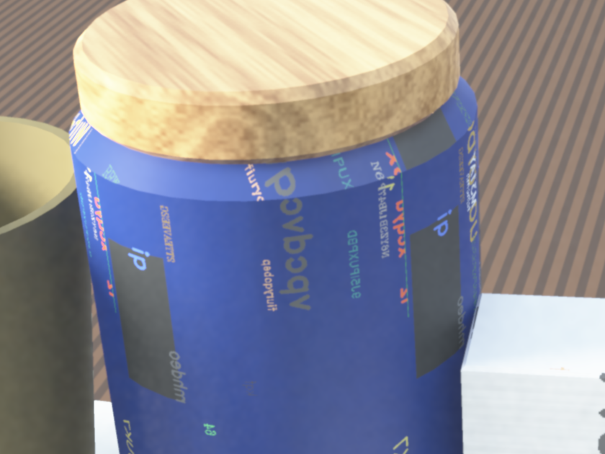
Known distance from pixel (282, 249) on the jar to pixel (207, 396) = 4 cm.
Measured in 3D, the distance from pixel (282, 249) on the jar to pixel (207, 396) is 4 cm.
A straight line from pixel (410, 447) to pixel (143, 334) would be 6 cm long.
